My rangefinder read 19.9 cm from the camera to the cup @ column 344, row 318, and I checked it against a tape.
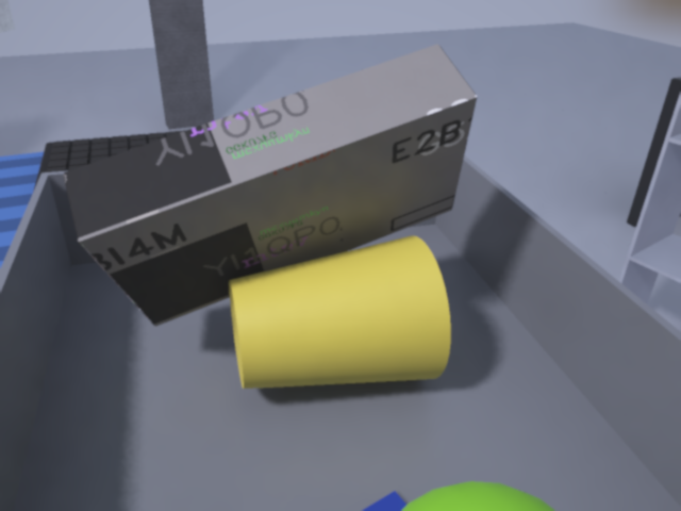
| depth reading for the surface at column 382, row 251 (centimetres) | 21.6 |
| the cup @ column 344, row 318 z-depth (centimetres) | 19.9 |
